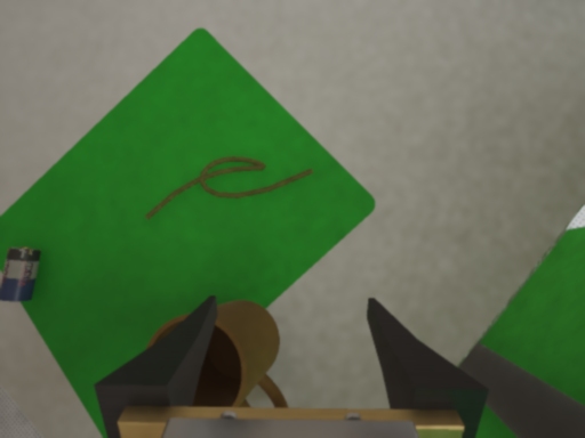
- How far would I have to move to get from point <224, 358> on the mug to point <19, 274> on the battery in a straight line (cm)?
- 21.5 cm
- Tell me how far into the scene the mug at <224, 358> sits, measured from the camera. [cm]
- 29.4 cm
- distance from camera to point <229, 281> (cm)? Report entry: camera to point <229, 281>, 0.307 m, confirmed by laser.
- 30.7 cm
